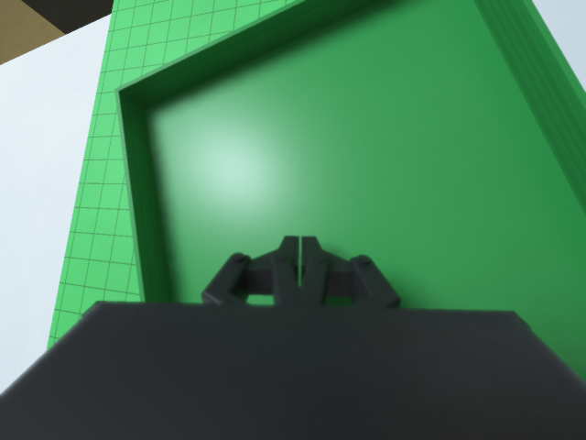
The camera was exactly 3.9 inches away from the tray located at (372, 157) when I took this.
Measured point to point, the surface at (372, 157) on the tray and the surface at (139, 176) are 4.3 inches apart.
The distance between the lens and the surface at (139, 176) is 4.5 inches.
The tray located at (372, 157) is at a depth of 3.9 inches.
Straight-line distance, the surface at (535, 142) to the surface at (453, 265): 2.1 inches.
